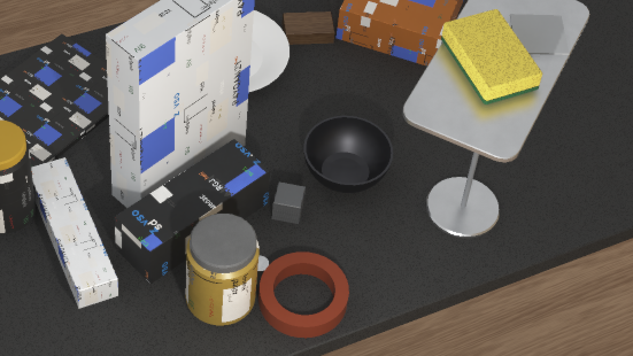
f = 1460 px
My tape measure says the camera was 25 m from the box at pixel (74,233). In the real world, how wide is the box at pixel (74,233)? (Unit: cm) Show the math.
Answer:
25 m can't be right, so I'll go by the picture.
Distance ≈ 178.2 cm
Edge pixels: (52, 240), (93, 223)
Apparent size = √((93 − 52)² + (240 − 223)²) = 44 px
Physical size = distance × apparent size ÷ focal length = 178.2 × 44 ÷ 1460 = 5.4 cm
